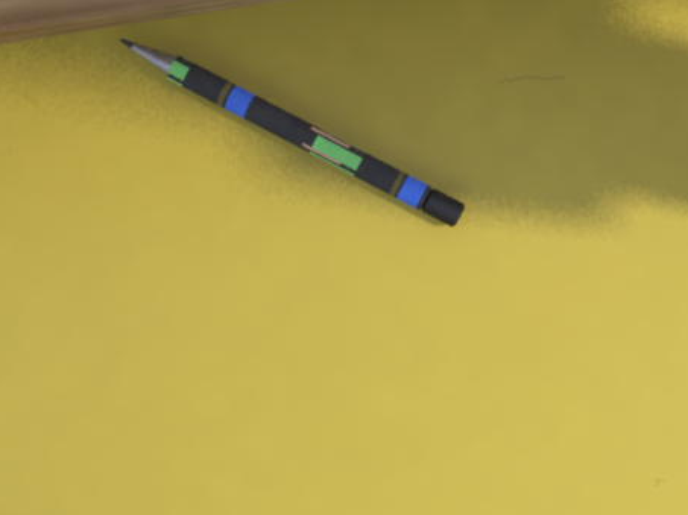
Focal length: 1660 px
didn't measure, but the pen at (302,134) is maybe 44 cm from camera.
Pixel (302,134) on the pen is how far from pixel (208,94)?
roughly 3.4 cm

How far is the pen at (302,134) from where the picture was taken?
Roughly 54.3 cm from the viewpoint.

